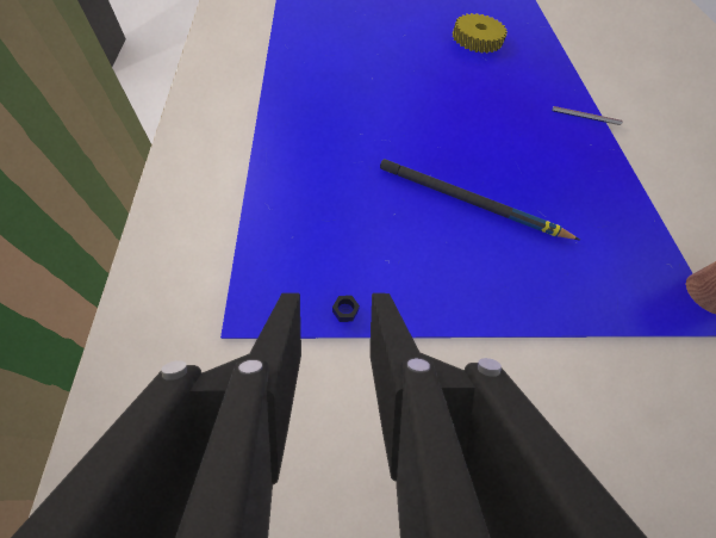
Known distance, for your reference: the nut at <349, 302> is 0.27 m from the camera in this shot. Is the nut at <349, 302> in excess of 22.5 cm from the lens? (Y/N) Y
